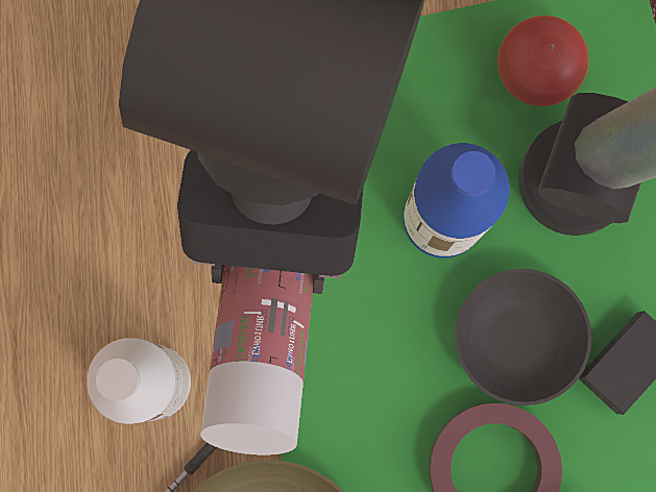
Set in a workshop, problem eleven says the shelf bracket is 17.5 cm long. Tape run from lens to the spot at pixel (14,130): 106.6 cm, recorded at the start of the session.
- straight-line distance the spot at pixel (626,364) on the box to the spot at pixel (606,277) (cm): 8
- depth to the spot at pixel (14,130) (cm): 106.6
